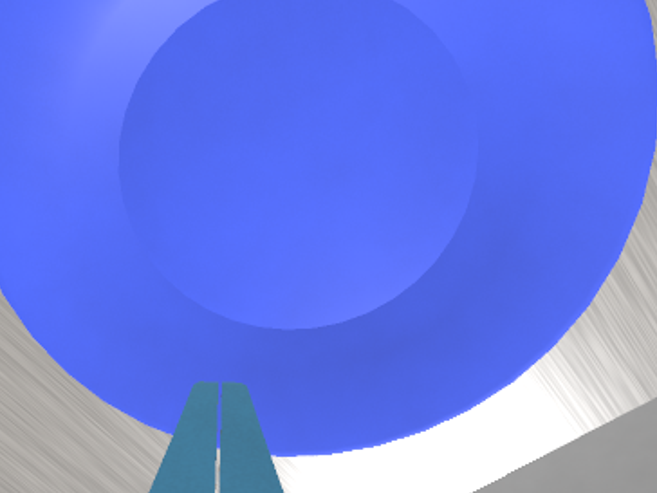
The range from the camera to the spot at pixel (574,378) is 28.7 cm.
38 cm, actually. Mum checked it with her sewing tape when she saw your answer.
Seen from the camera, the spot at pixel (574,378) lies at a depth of 38 cm.
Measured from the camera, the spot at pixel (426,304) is 34.1 cm away.
